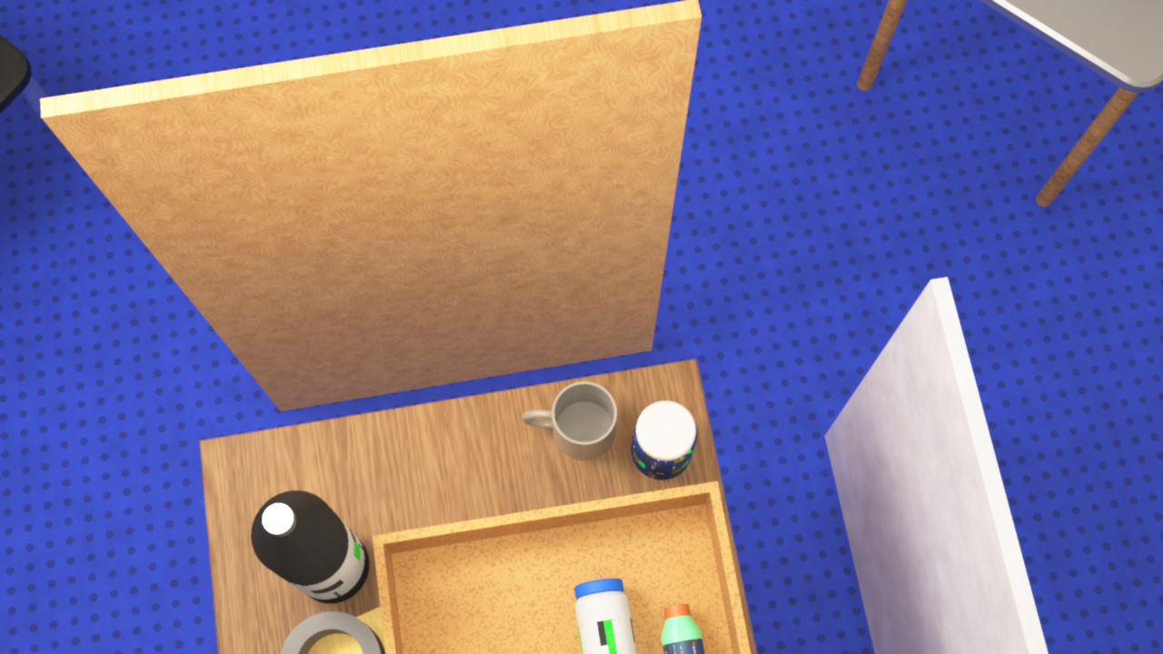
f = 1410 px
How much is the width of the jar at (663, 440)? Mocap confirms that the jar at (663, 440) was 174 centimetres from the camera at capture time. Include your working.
Distance from the camera ≈ 174.0 cm (from the question)
Edges: (633, 430), (693, 450)
Size in the image = √((693 − 633)² + (450 − 430)²) = 63 px
Real size = distance from the camera × size in the image ÷ focal length = 174.0 × 63 ÷ 1410 = 7.8 cm
